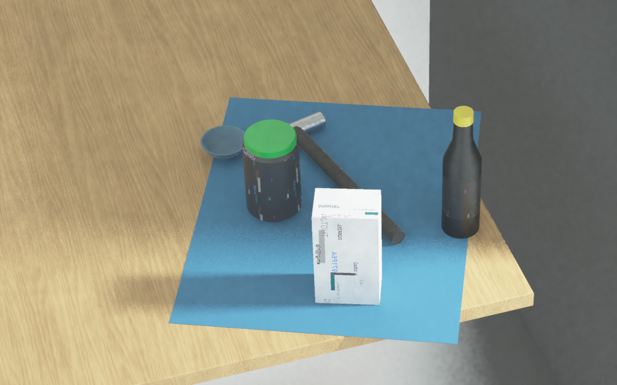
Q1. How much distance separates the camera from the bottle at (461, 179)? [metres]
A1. 2.8

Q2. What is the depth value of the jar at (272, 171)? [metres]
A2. 2.85

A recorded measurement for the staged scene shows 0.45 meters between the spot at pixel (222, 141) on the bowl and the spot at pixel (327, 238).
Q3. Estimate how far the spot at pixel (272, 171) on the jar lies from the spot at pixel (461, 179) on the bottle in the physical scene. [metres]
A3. 0.3

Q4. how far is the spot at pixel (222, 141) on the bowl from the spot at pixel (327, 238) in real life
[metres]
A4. 0.45

